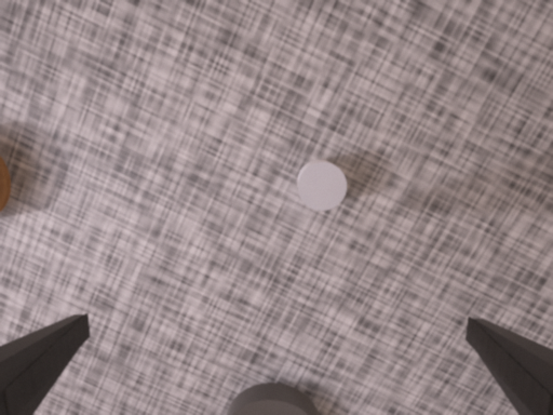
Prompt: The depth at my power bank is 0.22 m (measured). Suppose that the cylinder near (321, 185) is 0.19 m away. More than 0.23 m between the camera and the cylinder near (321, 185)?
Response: no

